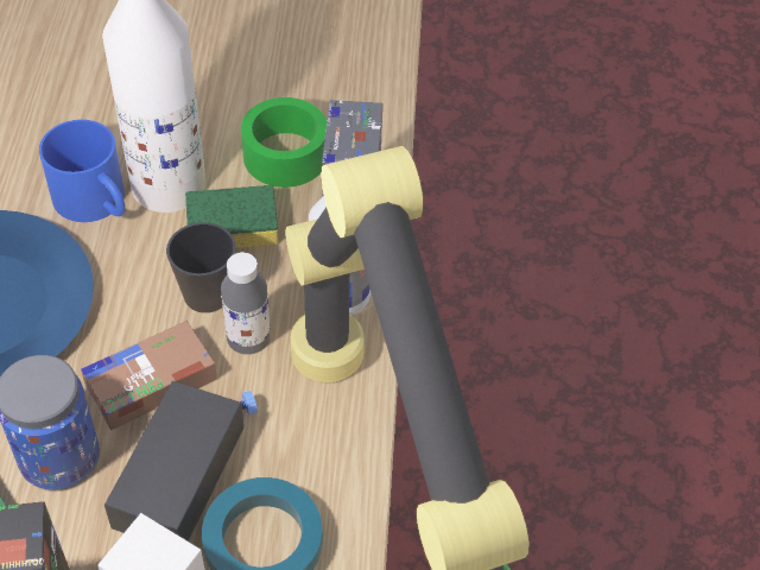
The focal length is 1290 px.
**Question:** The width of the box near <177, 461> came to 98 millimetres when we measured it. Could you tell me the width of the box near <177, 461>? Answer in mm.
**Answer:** 98 millimetres.

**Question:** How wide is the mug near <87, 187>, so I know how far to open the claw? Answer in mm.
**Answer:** 92 millimetres.

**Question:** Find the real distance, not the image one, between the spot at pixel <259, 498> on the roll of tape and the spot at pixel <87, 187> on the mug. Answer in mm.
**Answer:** 483 millimetres.

